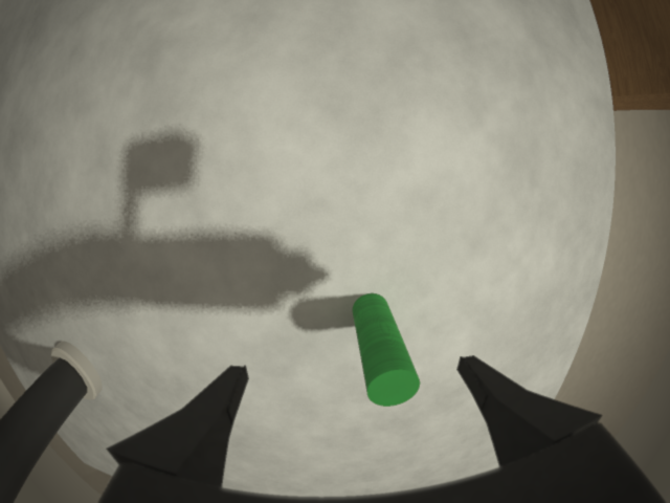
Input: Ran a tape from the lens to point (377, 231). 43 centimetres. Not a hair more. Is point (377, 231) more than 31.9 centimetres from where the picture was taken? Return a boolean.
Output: true
